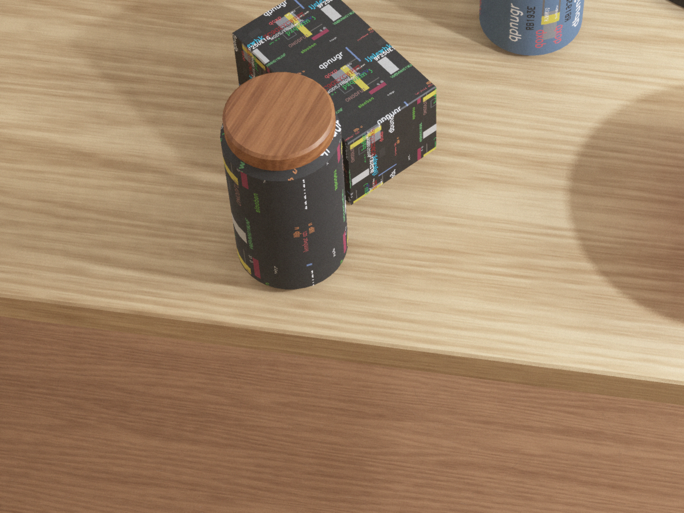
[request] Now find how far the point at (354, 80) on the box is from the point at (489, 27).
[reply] 6 inches
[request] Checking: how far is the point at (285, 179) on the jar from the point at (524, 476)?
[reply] 40 inches
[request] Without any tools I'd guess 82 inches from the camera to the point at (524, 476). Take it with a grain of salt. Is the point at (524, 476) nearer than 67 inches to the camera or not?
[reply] Nope
